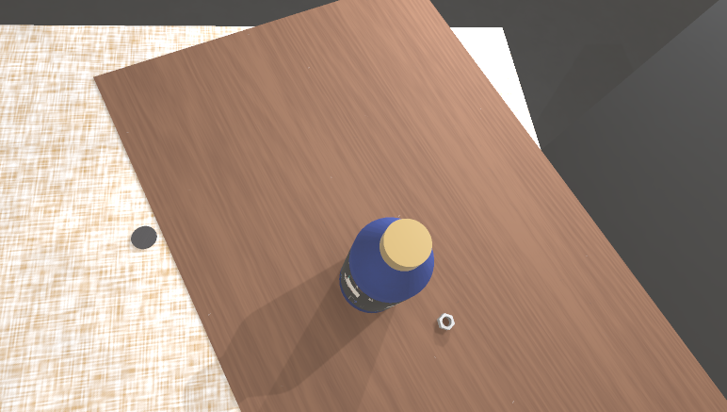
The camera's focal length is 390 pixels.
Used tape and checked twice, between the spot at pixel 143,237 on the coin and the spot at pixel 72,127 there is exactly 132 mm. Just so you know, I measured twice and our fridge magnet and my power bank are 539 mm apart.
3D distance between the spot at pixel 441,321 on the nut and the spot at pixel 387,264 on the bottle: 134 mm.
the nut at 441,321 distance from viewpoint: 346 mm.
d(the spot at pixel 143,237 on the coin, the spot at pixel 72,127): 132 mm.
